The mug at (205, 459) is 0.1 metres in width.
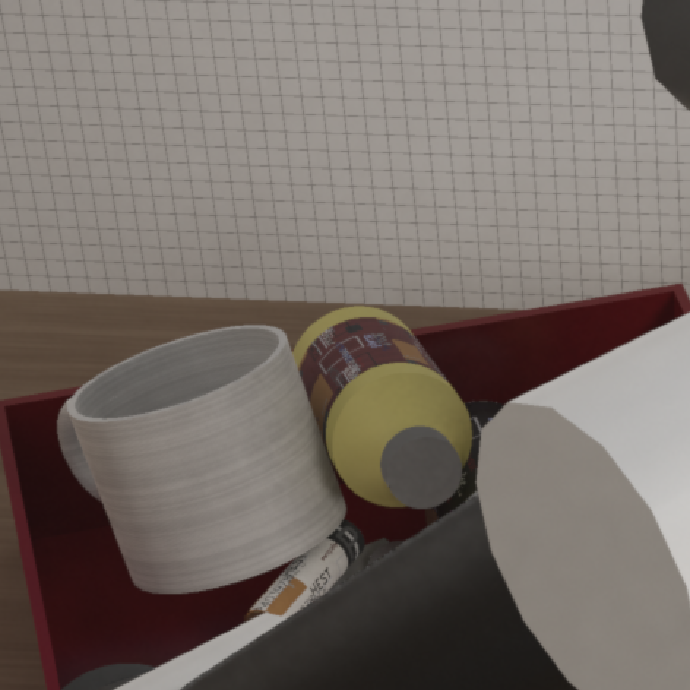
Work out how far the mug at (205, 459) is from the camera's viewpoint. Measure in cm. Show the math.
Physical size ≈ 10.0 cm (from the question)
Opposite edges: (98, 499), (314, 422)
Apparent size = √((314 - 98)² + (499 - 422)²) = 229 px
Focal length ≈ 3580 px
Distance from the camera = focal length × physical size / apparent size = 3580 × 10.0 / 229 = 156.3 cm
